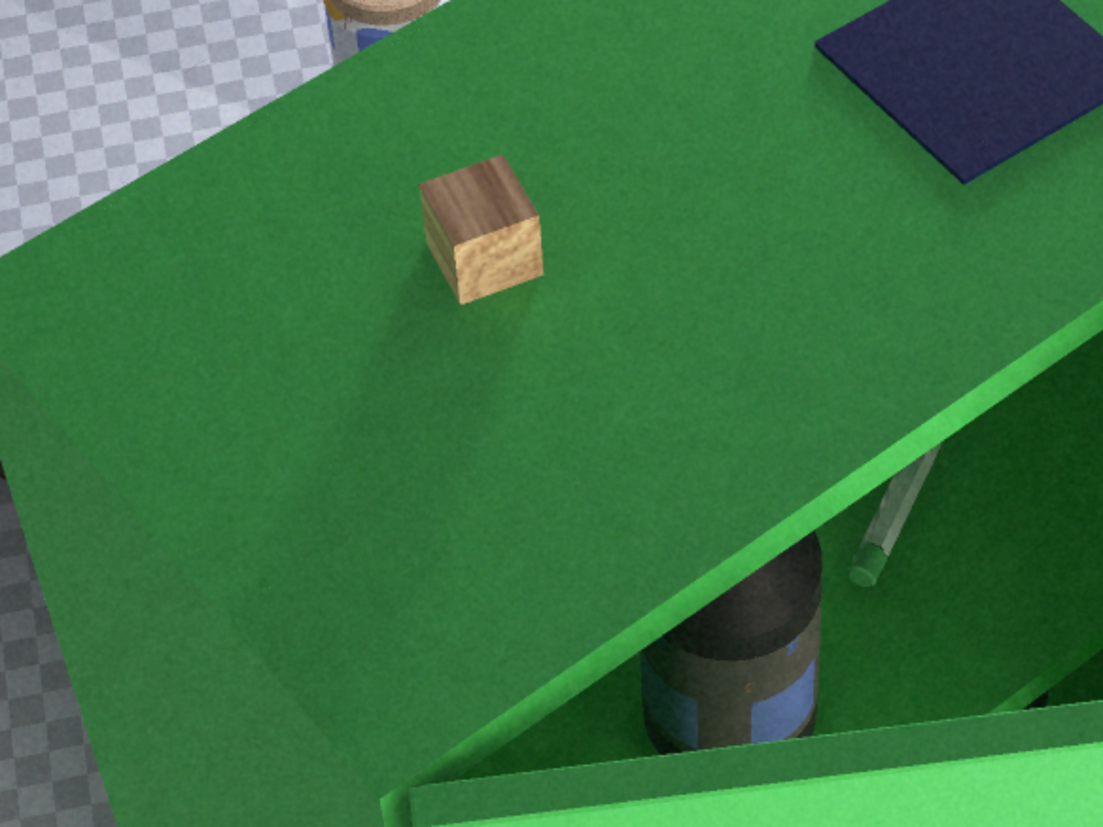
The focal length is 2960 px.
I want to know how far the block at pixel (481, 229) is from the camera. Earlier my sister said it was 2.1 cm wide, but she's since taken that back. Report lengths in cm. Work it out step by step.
Physical span ≈ 3.4 cm
Edge pixels: (430, 248), (535, 209)
Span in the image = √((535 - 430)² + (248 - 209)²) = 112 px
Depth = focal length × physical span / span in the image = 2960 × 3.4 / 112 = 89.9 cm
